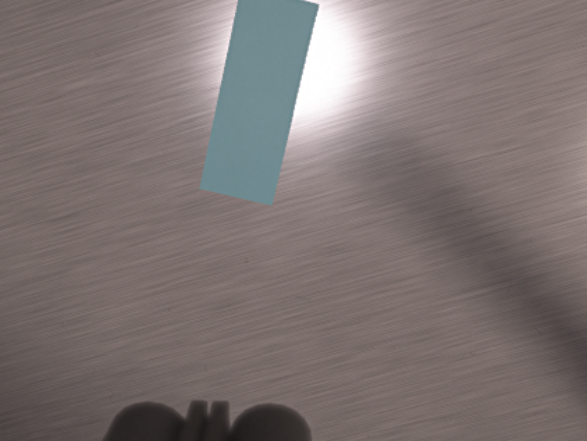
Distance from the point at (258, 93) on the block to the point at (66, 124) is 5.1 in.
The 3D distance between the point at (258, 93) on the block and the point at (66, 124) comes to 5.1 in.
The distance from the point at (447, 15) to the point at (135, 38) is 7.5 in.
